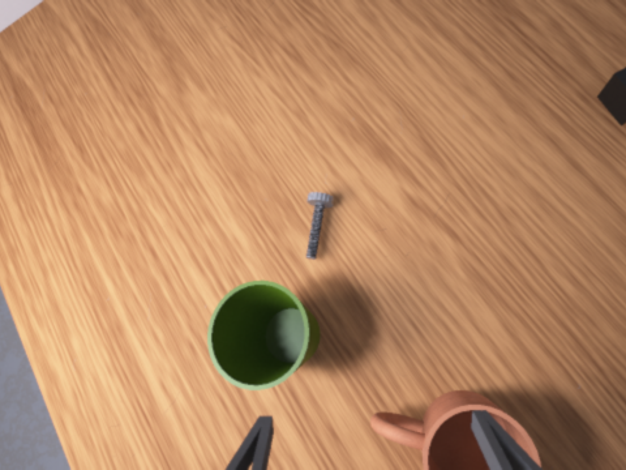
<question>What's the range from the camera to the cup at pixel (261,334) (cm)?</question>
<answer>35.4 cm.</answer>
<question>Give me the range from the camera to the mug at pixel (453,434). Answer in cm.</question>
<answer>30.6 cm.</answer>
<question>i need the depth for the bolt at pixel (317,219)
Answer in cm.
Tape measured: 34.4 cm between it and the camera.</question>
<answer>34.4 cm.</answer>
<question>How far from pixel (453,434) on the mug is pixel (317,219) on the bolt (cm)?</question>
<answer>19.2 cm.</answer>
